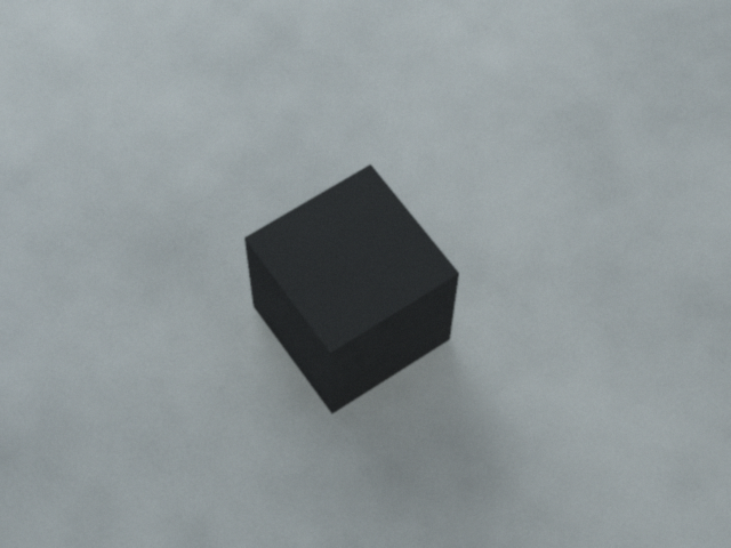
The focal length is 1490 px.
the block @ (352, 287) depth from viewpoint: 18 inches.
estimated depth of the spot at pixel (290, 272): 18 inches.
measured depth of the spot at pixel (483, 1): 22 inches.
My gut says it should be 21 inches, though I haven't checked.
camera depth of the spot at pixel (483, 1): 22 inches.
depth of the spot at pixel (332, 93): 21 inches.
